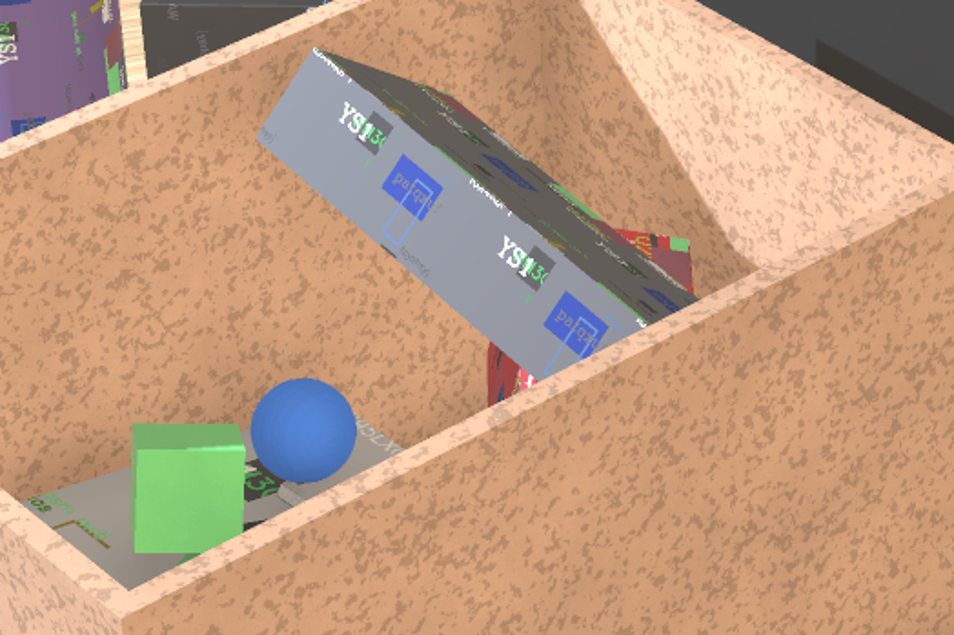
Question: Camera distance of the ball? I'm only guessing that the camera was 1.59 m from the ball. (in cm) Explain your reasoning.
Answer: Physical span ≈ 3.9 cm
Edges: (252, 431), (355, 431)
Span in pixels = 355 - 252 = 103 px
Focal length ≈ 3970 px
Distance from the camera = focal length × physical span / span in pixels = 3970 × 3.9 / 103 = 150.3 cm
